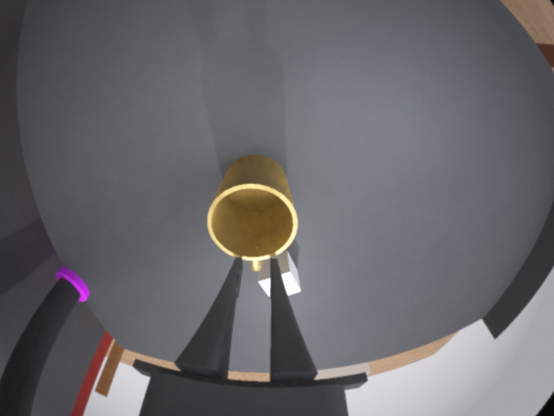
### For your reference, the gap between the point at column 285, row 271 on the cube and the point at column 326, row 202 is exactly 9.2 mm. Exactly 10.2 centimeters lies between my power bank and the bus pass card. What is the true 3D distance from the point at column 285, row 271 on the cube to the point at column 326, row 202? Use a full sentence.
About 9.2 centimeters, going by the photo. Is 9.2 mm a typo?

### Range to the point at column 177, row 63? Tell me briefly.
Its depth is about 16 centimeters.

